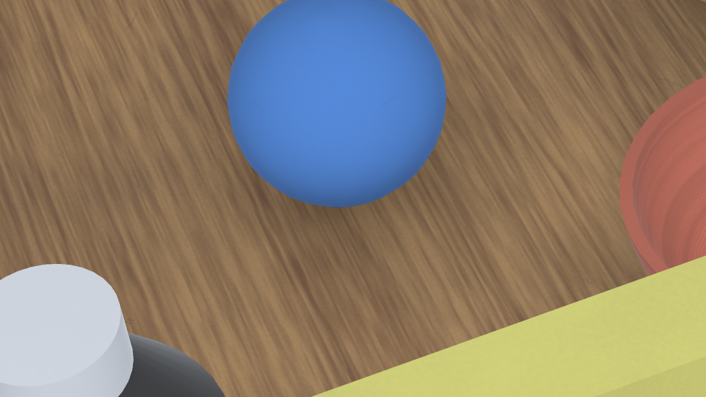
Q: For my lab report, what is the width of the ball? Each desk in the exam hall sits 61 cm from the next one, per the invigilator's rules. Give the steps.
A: Distance ≈ 65.5 cm
Edges: (240, 148), (433, 46)
Apparent size = √((433 − 240)² + (148 − 46)²) = 218 px
Focal length ≈ 2650 px
Physical size = distance × apparent size / focal length = 65.5 × 218 / 2650 = 5.4 cm
